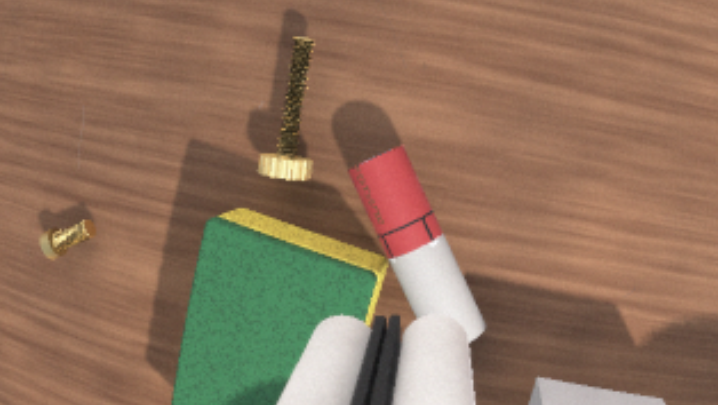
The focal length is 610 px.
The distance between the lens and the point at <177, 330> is 246 mm.
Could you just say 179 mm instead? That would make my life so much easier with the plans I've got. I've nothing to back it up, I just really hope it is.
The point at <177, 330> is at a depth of 246 mm.
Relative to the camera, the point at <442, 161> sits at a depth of 215 mm.
